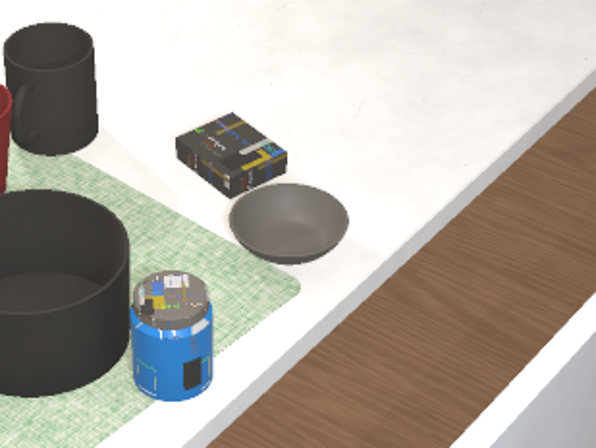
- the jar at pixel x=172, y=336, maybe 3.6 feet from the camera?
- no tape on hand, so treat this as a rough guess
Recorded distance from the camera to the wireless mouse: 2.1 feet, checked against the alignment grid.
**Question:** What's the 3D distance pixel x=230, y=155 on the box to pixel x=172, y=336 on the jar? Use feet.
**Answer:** 1.1

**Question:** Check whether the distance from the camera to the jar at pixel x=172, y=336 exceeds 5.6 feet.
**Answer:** nope

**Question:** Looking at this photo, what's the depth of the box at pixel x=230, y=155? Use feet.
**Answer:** 5.7

